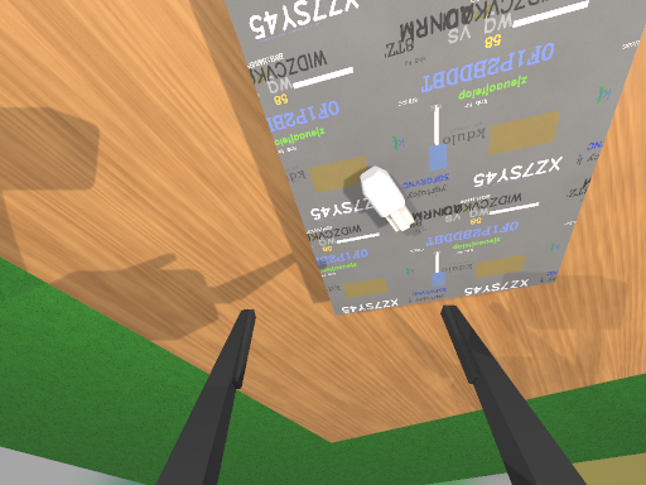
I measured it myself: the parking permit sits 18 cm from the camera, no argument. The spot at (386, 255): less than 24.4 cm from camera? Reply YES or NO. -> YES
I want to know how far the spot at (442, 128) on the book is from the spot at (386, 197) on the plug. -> Approx. 4.2 cm
